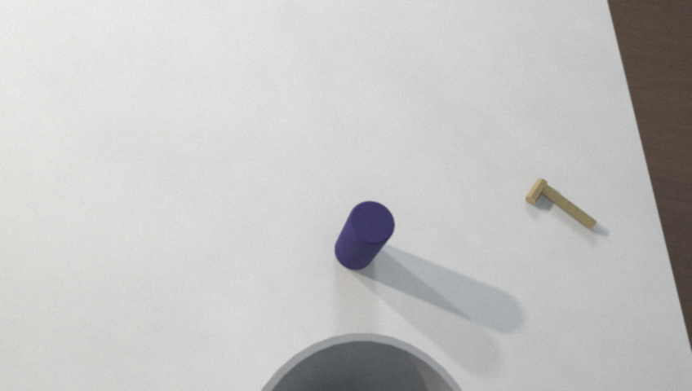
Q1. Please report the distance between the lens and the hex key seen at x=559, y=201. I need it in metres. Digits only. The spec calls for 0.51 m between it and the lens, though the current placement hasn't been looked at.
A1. 0.343

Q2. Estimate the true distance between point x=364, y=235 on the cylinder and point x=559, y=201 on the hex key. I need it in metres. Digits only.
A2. 0.171

